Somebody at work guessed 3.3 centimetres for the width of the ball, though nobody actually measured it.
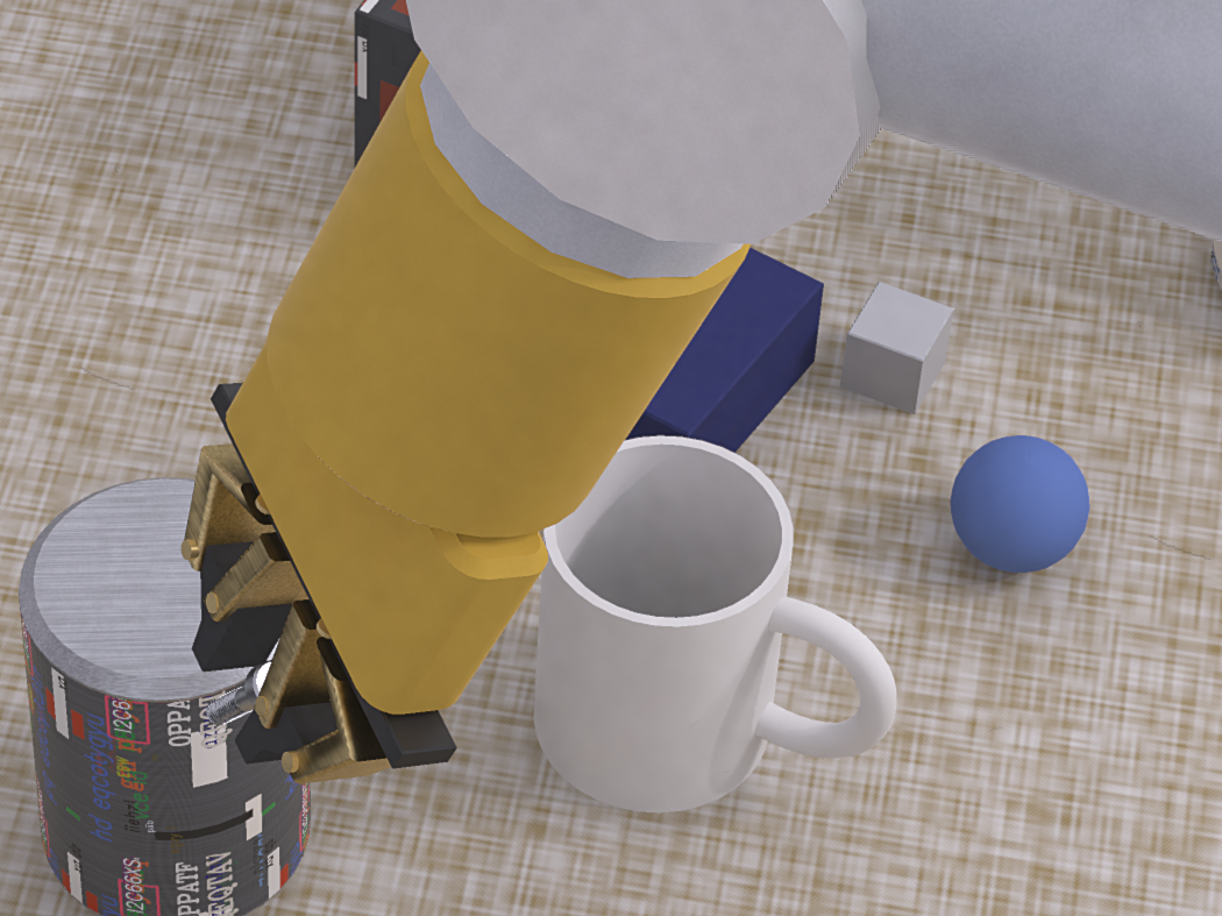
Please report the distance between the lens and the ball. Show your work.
True span ≈ 3.9 cm
Edge pixels: (951, 503), (1088, 503)
Apparent span = 1088 - 951 = 137 px
Focal length ≈ 4160 px
Distance = focal length * true span / apparent span = 4160 * 3.9 / 137 = 118.4 cm
